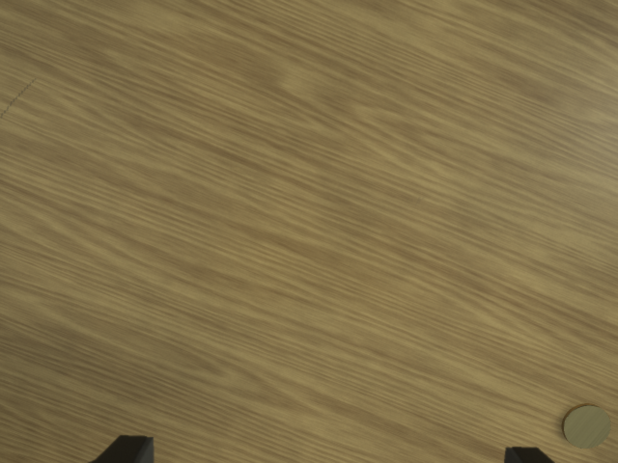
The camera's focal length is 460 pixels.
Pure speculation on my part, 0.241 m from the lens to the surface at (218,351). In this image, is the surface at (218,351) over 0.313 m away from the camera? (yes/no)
no
